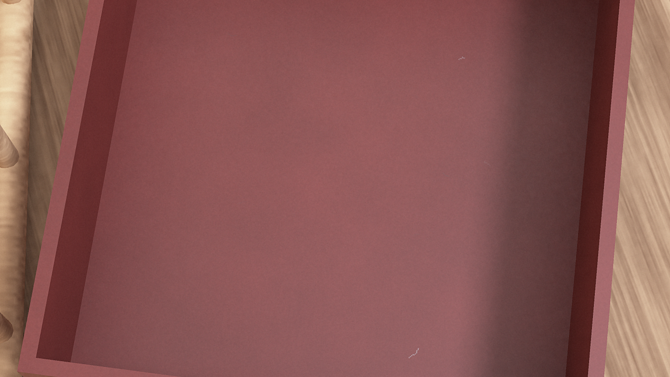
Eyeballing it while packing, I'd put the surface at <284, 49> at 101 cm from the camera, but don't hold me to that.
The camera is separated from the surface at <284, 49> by 45 cm.
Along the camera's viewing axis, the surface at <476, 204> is 43 cm out.
